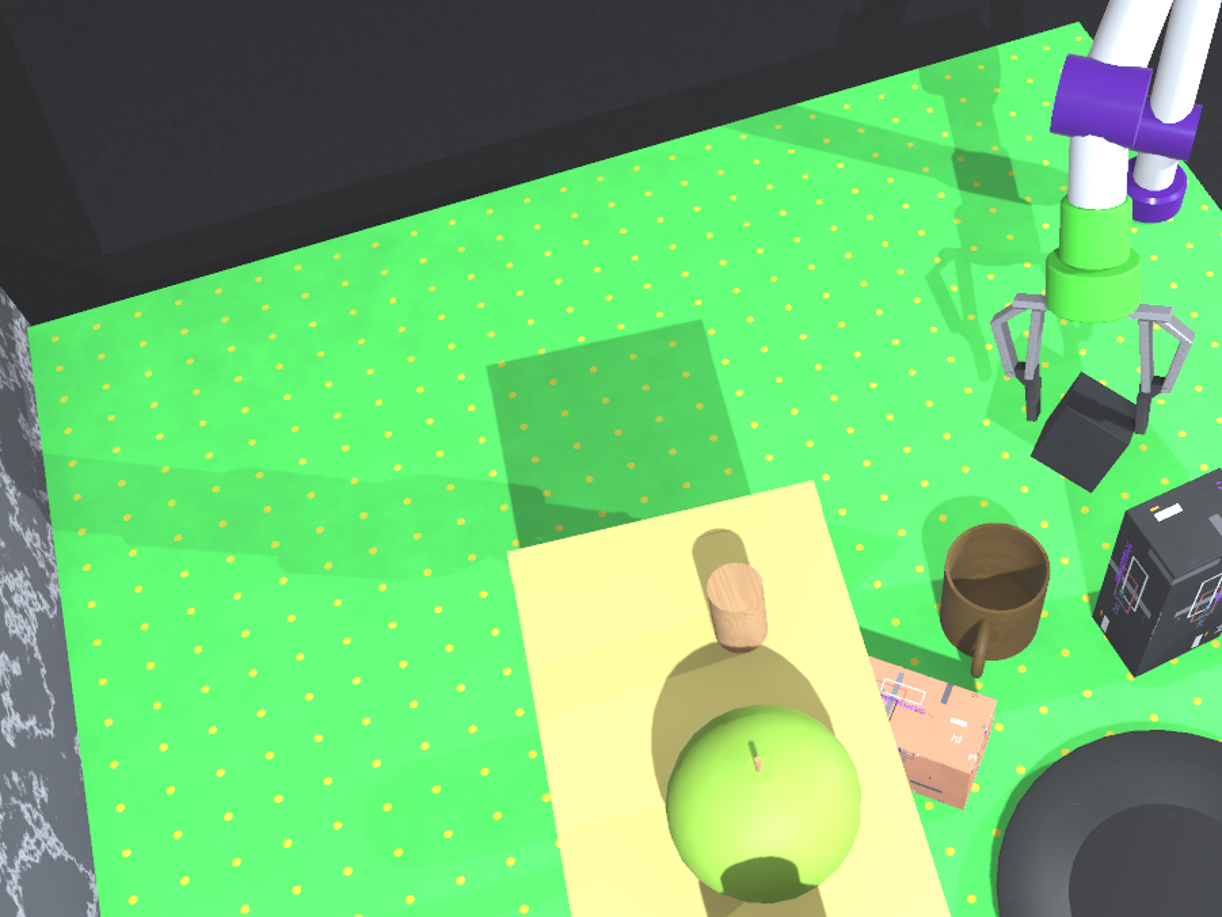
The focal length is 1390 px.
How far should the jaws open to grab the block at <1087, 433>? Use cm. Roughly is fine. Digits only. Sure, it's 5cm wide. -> 5
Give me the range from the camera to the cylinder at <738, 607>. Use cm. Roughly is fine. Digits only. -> 52
